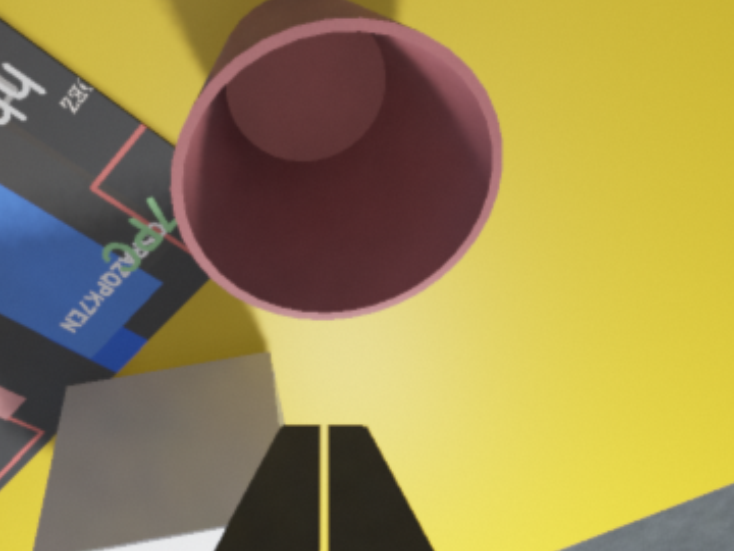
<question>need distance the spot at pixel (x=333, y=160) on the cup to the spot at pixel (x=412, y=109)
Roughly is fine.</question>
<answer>It's about 0.04 meters.</answer>
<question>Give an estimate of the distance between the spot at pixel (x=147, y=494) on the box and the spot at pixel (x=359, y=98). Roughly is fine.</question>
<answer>My estimate is 0.17 meters.</answer>
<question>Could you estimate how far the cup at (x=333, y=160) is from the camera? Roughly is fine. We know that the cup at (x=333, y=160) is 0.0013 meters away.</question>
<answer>Roughly 0.27 meters. The 0.0013 meters figure must have the wrong number or unit.</answer>
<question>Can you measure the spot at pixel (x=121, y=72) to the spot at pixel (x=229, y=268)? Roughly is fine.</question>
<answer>Approximately 0.09 meters.</answer>
